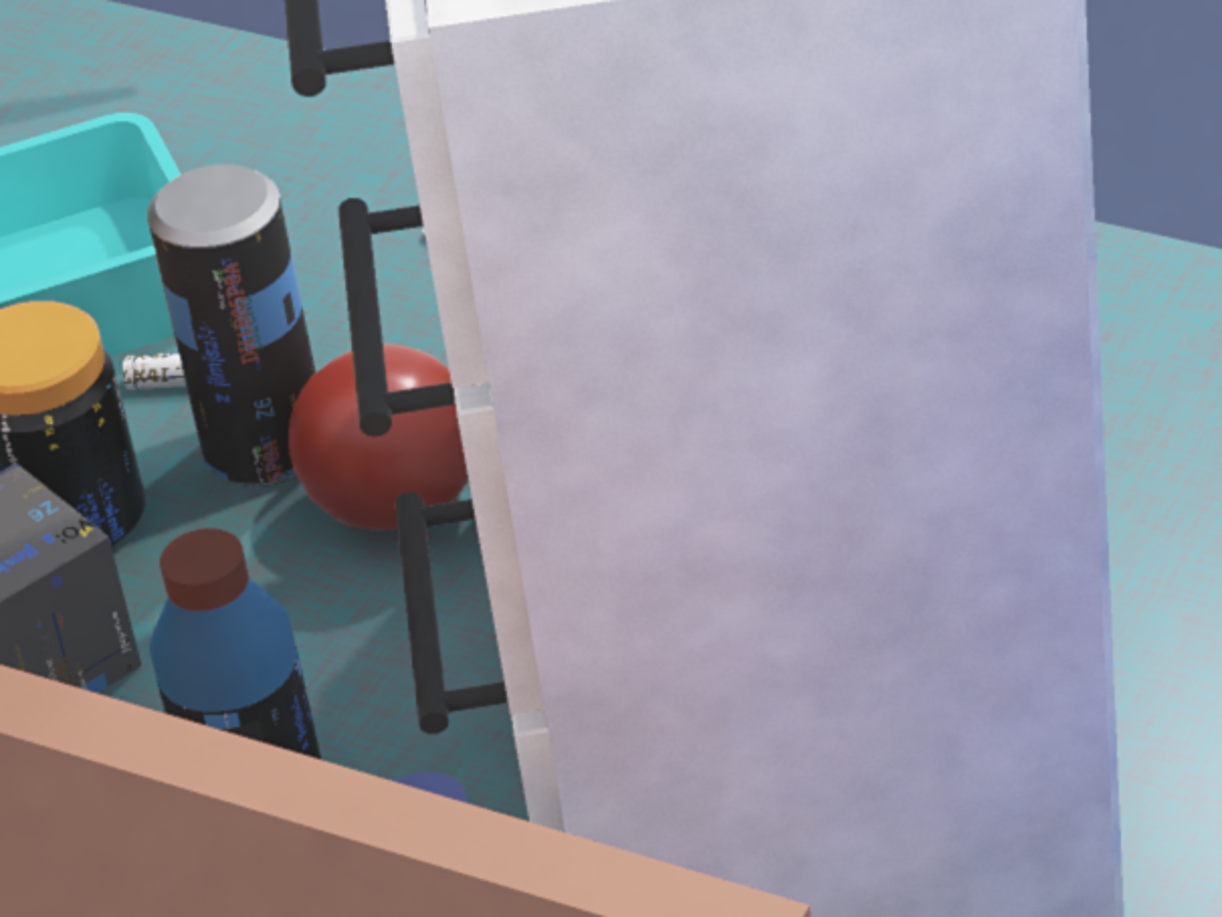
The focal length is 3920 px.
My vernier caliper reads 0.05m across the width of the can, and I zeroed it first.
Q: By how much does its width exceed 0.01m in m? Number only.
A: 0.04
